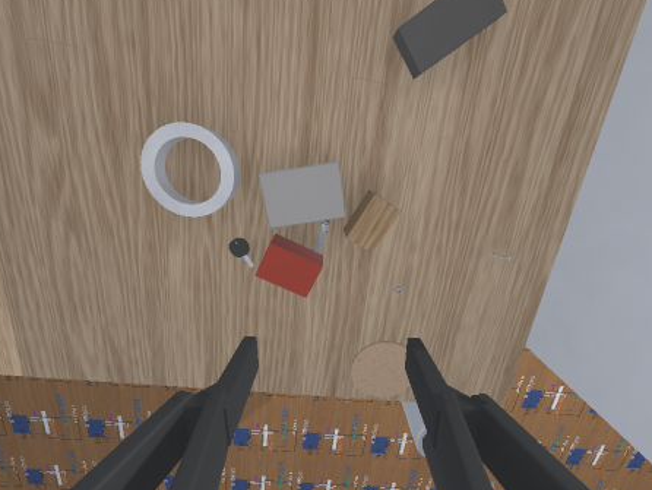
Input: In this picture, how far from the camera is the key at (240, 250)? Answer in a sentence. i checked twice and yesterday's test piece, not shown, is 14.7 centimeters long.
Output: I'd say 38.9 centimeters.
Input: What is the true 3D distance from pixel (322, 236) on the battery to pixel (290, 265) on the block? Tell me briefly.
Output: 5.9 centimeters
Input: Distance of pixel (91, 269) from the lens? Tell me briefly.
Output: Approximately 39.8 centimeters.
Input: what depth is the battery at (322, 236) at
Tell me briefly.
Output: About 37.7 centimeters from the camera.
